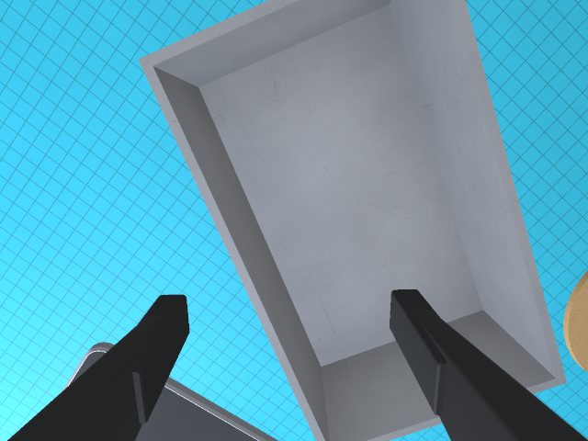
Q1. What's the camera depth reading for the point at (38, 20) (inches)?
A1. 7.1 inches

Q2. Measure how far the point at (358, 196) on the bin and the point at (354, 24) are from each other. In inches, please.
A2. 3.3 inches

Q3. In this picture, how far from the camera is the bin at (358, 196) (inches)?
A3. 7.8 inches

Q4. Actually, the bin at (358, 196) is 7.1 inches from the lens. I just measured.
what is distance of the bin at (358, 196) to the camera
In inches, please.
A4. 7.1 inches

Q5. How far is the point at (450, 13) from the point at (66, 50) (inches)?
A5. 6.4 inches

